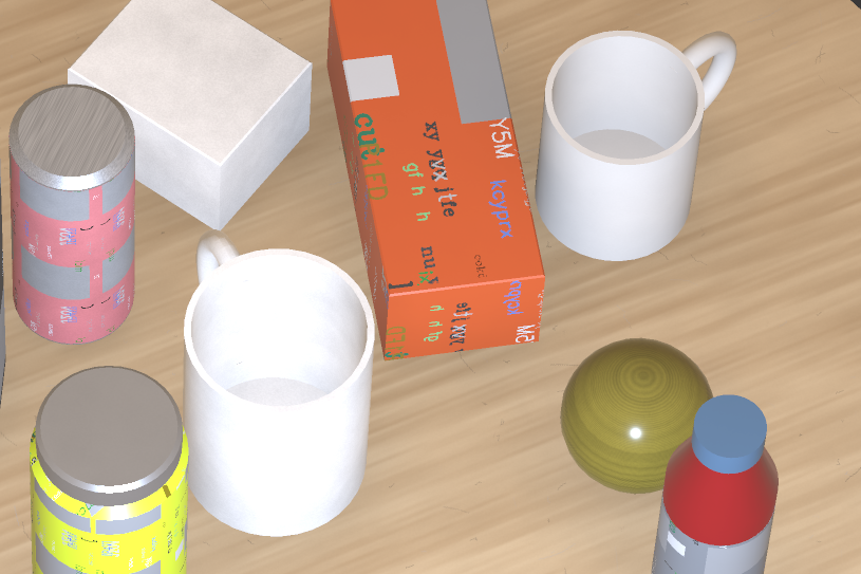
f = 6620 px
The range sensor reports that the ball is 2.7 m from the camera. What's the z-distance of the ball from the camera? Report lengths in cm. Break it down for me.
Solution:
Distance from the camera = 270.0 cm, as given
Answer: 270.0 cm
